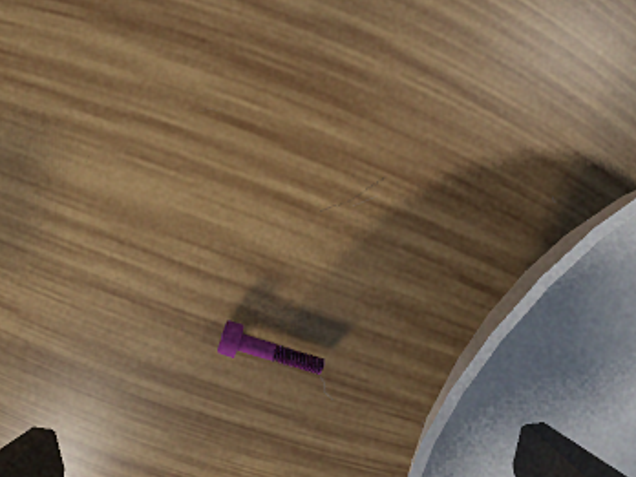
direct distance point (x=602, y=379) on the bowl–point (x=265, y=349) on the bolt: 4.5 inches
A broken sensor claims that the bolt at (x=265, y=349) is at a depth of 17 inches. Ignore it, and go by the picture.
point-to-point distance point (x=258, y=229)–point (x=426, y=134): 1.9 inches
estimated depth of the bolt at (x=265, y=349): 4.9 inches
